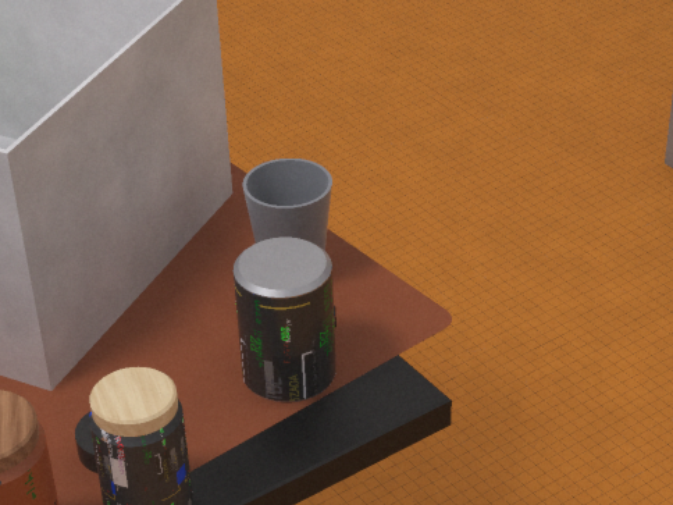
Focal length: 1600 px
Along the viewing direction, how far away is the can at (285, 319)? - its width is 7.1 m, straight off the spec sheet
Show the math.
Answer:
7.1 m can't be right, so I'll go by the picture.
Physical span ≈ 7.1 cm
Edge pixels: (238, 321), (333, 318)
Apparent span = √((333 − 238)² + (321 − 318)²) = 95 px
Distance = focal length × physical span / apparent span = 1600 × 7.1 / 95 = 119.6 cm
